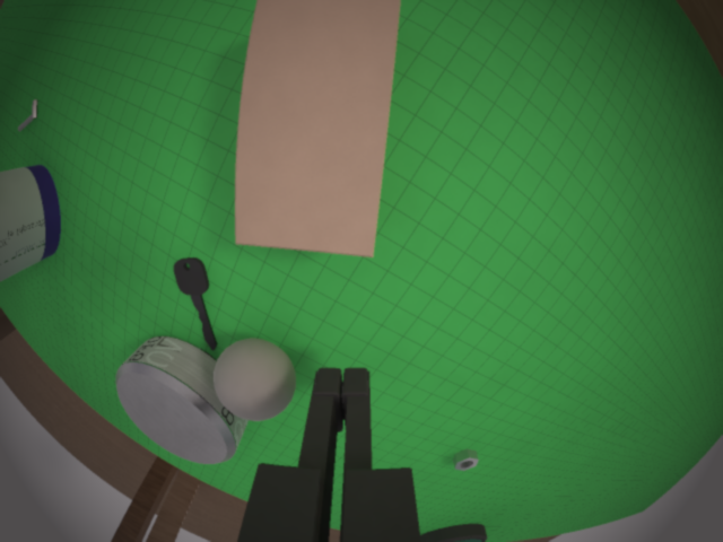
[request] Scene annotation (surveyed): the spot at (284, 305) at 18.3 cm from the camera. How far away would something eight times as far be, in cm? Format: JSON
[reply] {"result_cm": 146.4}
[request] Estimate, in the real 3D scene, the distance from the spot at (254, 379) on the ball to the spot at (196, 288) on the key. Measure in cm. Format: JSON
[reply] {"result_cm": 7.7}
